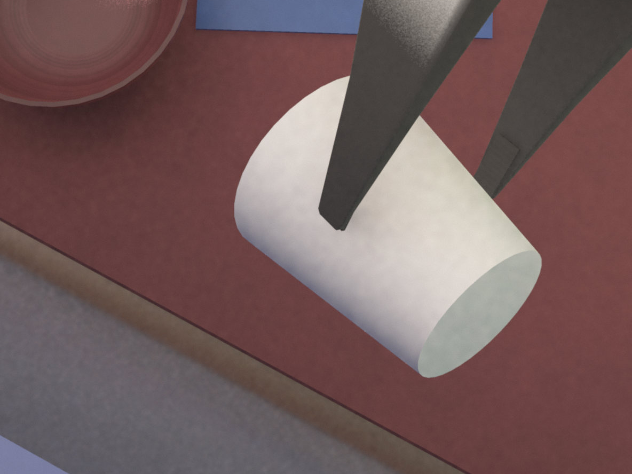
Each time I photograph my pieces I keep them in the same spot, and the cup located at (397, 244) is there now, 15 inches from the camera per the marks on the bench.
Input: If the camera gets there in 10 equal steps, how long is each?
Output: 1.5 inches
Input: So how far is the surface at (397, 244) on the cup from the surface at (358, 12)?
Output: 15.5 inches
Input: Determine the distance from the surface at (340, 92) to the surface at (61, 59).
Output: 15 inches
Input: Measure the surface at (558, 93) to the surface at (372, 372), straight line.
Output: 13 inches
